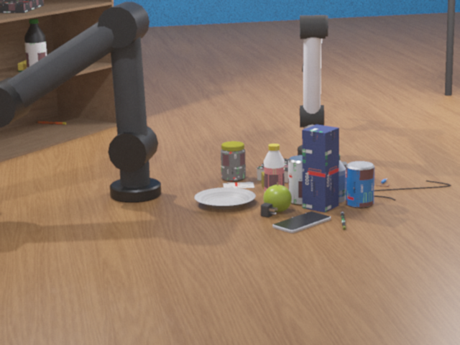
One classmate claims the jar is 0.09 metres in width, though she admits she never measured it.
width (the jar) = 0.07 metres
